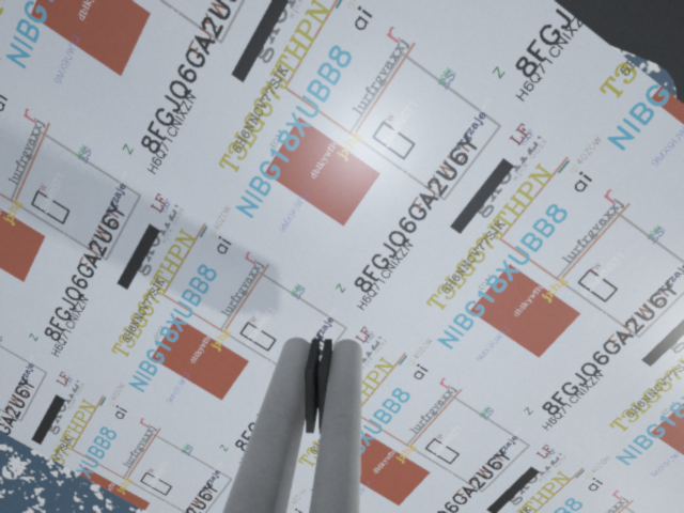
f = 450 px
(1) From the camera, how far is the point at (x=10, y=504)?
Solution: Maybe 6.8 in.
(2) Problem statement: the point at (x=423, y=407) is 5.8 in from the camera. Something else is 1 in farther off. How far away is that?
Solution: It works out to 6.8 in.
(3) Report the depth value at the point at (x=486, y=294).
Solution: That's 5.3 in.
